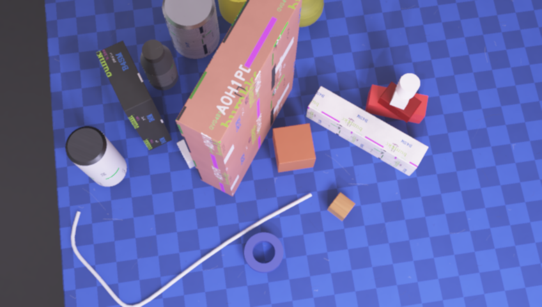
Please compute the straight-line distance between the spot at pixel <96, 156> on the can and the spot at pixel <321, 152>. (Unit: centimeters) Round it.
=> 33
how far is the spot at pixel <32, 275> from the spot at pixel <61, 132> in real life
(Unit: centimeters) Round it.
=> 68
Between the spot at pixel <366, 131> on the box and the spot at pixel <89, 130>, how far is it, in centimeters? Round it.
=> 38
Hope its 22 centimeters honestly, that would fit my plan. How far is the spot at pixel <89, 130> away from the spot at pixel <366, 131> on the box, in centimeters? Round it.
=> 38
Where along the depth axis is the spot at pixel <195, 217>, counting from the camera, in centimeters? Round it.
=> 95
